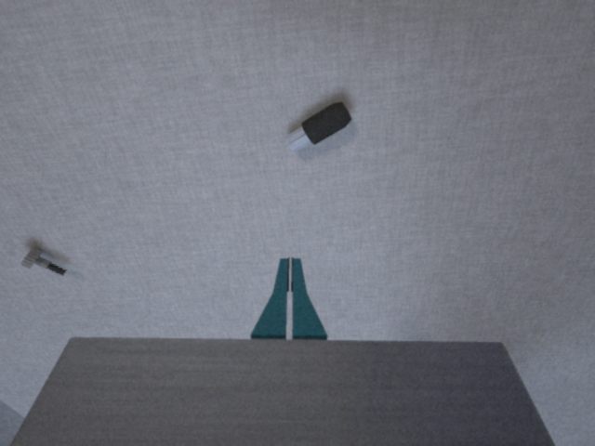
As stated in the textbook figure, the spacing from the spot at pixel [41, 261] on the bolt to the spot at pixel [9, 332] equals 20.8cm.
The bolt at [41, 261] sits 40.5cm from the camera.
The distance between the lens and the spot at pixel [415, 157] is 32.8cm.
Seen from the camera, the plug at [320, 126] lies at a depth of 29.6cm.
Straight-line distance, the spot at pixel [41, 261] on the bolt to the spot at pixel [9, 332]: 20.8cm.
